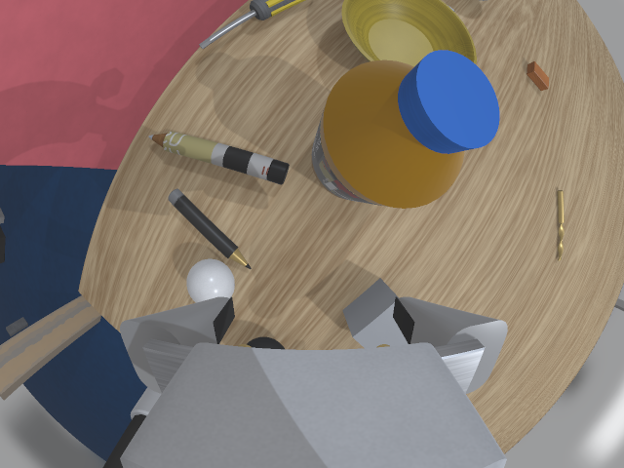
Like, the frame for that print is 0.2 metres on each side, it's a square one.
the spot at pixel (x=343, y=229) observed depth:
0.2 metres.
